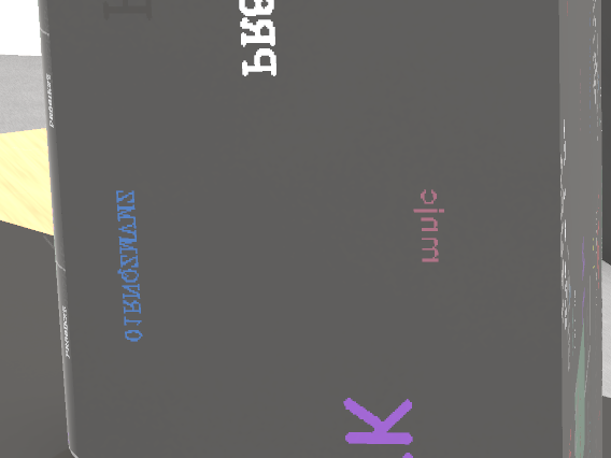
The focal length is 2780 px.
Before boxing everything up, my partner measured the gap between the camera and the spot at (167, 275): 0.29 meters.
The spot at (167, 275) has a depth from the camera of 0.29 meters.
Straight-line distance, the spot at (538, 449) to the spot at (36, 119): 3.118 meters.
